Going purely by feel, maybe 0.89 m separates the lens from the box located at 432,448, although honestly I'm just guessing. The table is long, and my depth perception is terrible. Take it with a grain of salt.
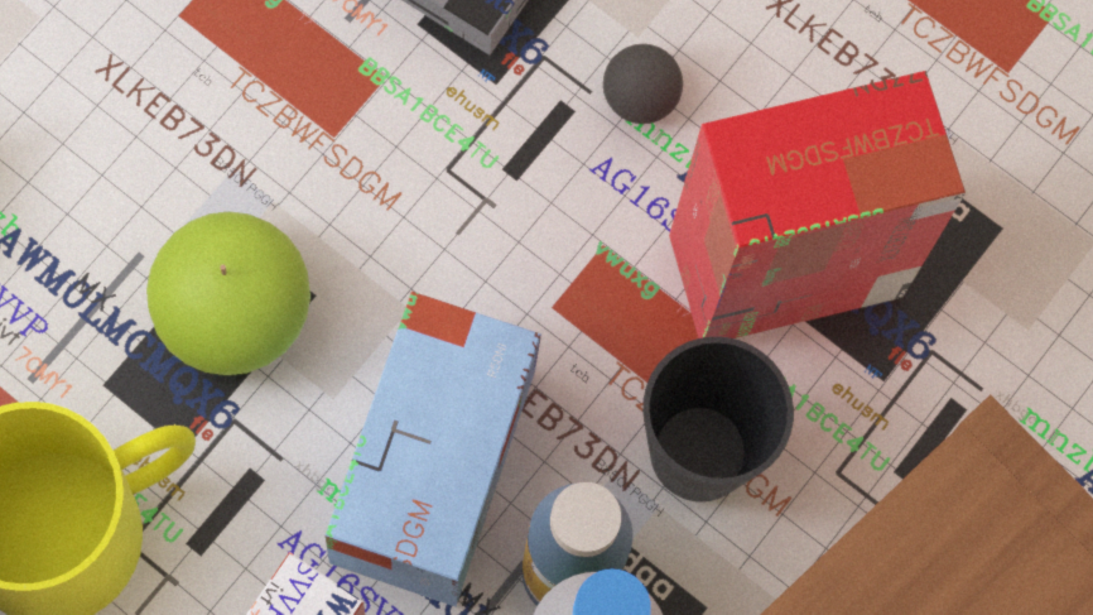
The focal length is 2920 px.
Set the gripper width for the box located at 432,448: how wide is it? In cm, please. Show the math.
Depth ≈ 133.0 cm
Opposite edges: (363, 425), (499, 470)
Size in the image = √((499 − 363)² + (470 − 425)²) = 143 px
Real size = depth × size in the image ÷ focal length = 133.0 × 143 ÷ 2920 = 6.5 cm
